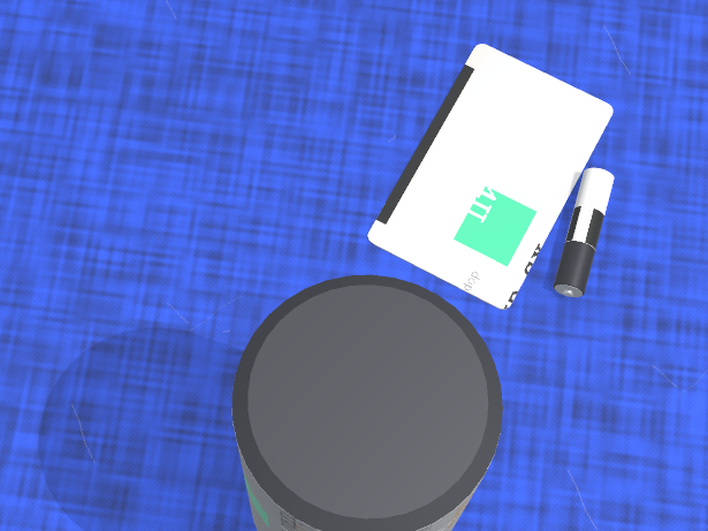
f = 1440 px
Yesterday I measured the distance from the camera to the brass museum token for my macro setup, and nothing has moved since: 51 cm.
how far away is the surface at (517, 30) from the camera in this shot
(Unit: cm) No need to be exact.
52 cm
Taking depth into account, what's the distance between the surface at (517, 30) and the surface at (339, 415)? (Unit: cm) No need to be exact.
22 cm
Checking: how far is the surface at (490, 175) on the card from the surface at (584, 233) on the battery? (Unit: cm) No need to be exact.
4 cm
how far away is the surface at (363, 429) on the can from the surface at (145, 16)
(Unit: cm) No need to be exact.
23 cm
